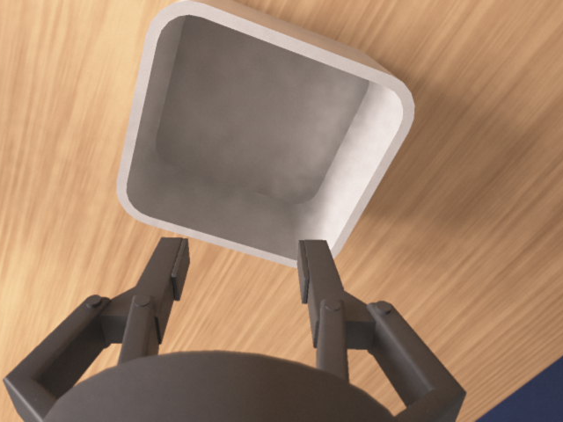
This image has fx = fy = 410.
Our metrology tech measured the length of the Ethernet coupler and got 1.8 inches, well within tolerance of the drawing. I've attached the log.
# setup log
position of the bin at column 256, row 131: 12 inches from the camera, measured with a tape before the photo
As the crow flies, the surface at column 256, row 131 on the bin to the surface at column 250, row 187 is 2 inches.
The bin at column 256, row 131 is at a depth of 12 inches.
